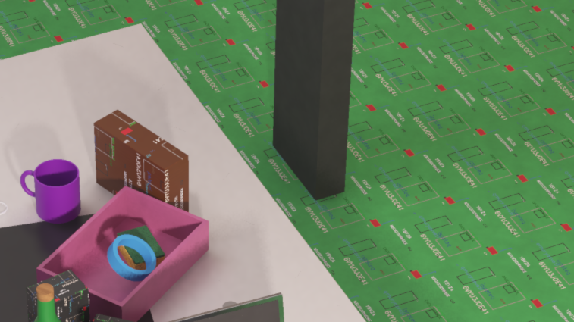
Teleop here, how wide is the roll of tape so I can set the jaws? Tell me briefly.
The physical width of the roll of tape comes out to 0.09 metres.
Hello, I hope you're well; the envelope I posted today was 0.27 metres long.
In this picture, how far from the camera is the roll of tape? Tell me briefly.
The distance between the lens and the roll of tape is 4.2 metres.
